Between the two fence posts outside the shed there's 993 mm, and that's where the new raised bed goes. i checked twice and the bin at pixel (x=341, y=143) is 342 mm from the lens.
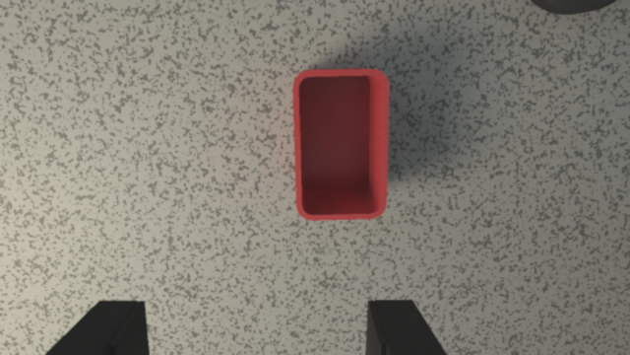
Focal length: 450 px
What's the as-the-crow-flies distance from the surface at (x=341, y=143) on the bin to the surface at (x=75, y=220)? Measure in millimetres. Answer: 216 mm.
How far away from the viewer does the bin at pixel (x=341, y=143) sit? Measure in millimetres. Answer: 342 mm.
